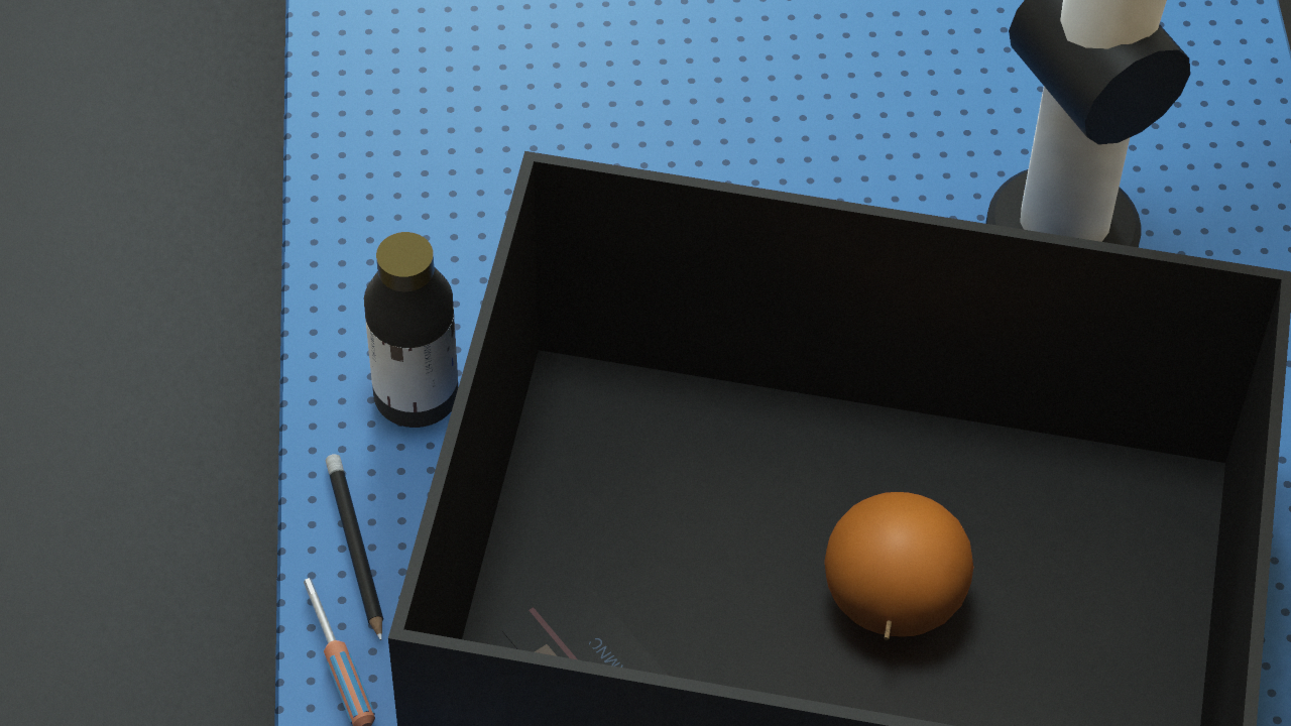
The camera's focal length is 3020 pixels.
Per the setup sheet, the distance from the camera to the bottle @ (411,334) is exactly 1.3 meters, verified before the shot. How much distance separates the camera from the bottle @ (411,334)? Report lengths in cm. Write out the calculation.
Depth = 130.0 cm (your figure)
There's nothing to calculate: the depth is 130.0 cm.
